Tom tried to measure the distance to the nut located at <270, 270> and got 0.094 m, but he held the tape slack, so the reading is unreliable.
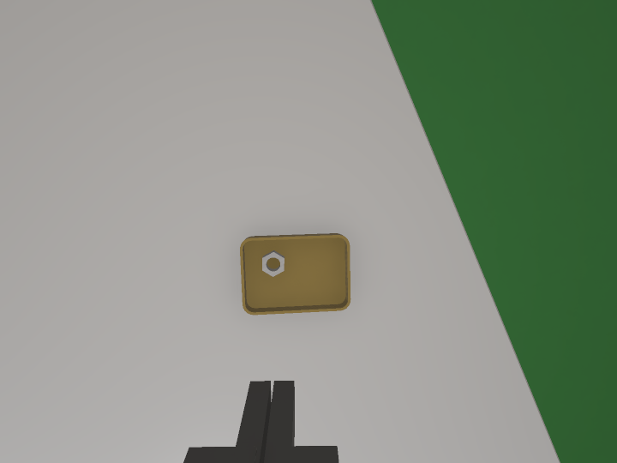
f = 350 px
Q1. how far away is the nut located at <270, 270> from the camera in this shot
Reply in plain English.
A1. The depth is 0.309 m.

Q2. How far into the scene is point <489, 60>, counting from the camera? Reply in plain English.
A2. Looks like 1.161 m.

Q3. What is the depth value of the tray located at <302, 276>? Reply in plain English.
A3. Looks like 0.321 m.

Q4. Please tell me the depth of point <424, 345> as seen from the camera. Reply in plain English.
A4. Roughly 0.339 m from the viewpoint.

